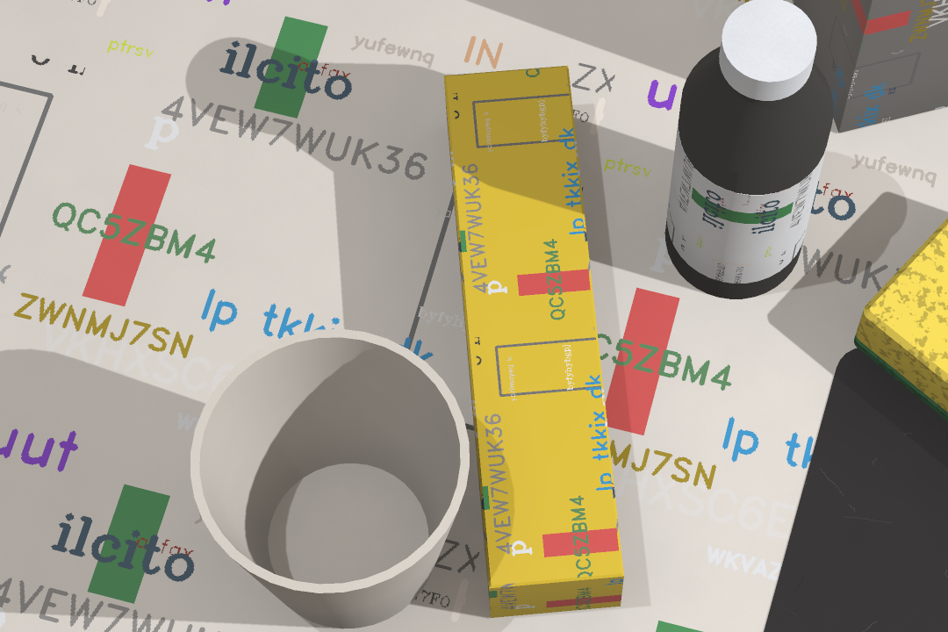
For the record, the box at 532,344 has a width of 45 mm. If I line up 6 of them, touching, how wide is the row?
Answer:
270 mm.
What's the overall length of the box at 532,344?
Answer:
196 mm.
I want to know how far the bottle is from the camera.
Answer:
815 mm.
